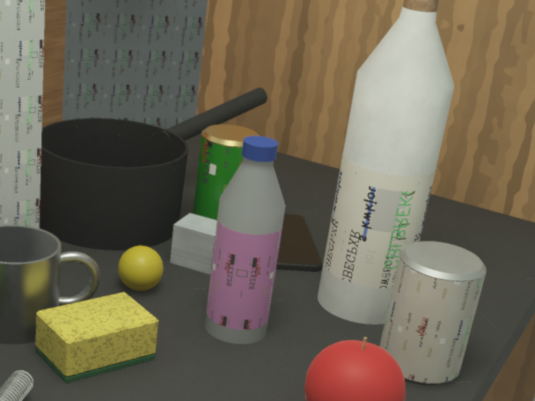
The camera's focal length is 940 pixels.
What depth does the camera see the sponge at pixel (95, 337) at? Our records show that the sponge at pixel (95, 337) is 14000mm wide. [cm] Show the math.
14000mm can't be right, so I'll go by the picture.
True size ≈ 6.7 cm
Opposite edges: (88, 299), (104, 372)
Apparent size = √((104 − 88)² + (372 − 299)²) = 75 px
Distance = focal length × true size ÷ apparent size = 940 × 6.7 ÷ 75 = 84.0 cm
